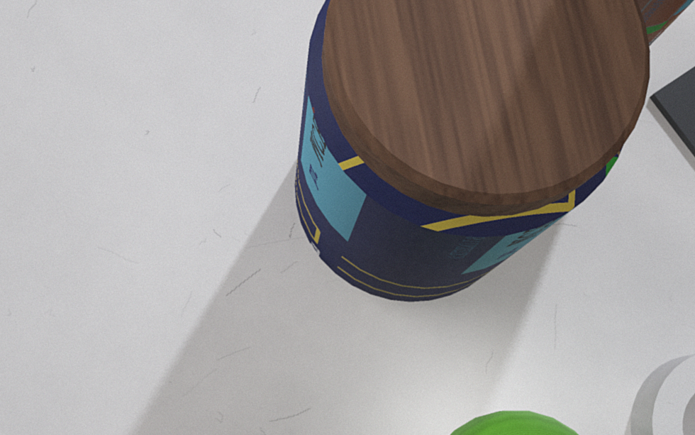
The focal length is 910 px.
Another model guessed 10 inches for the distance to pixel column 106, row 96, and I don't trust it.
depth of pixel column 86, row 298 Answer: Approximately 12 inches.
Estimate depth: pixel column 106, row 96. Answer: Approximately 13 inches.
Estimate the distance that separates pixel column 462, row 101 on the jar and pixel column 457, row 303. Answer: Approximately 5 inches.
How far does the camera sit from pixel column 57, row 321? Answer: Approximately 12 inches.
